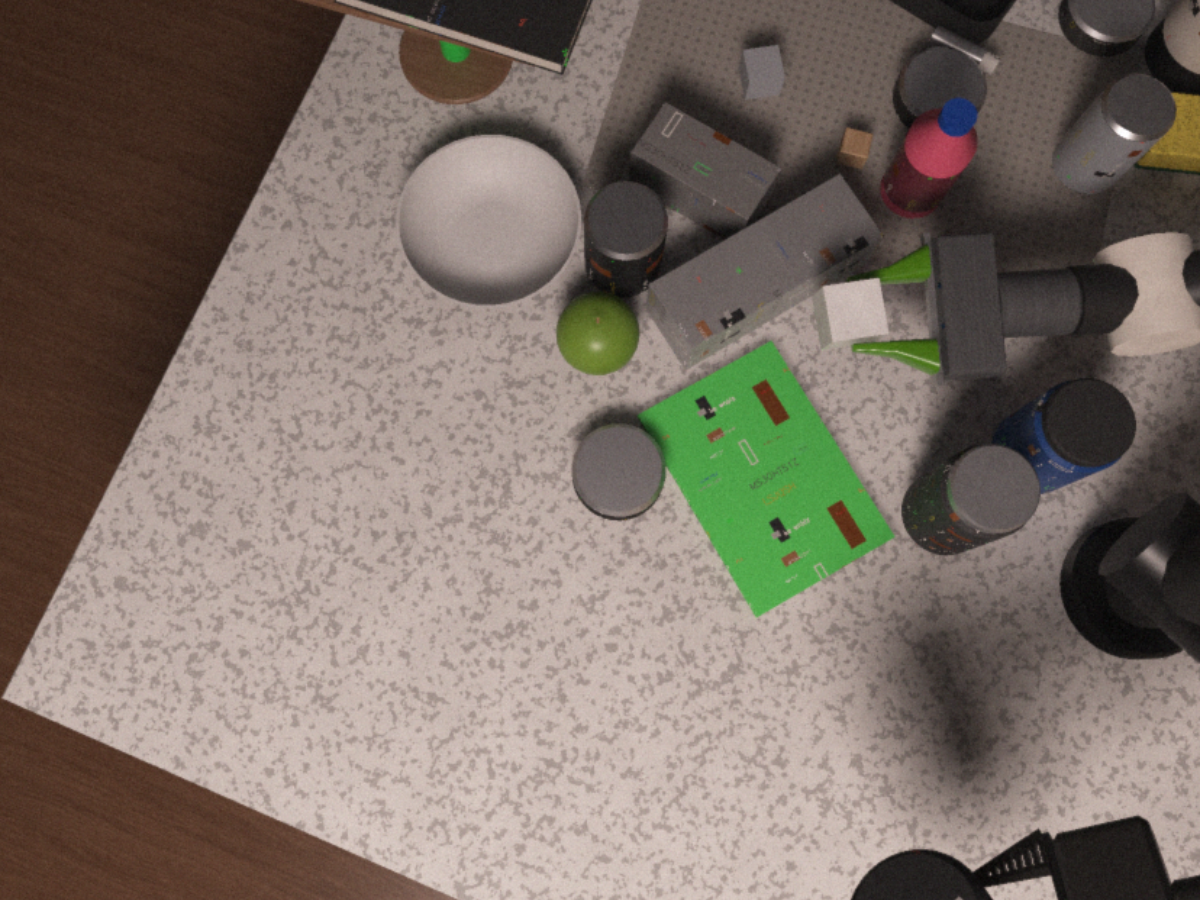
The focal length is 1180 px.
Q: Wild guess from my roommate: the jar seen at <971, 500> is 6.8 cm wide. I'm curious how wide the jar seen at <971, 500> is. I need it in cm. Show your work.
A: Depth ≈ 93.7 cm
Edge pixels: (949, 458), (991, 541)
Span in pixels = √((991 − 949)² + (541 − 458)²) = 93 px
Real span = depth × span in pixels / focal length = 93.7 × 93 / 1180 = 7.4 cm
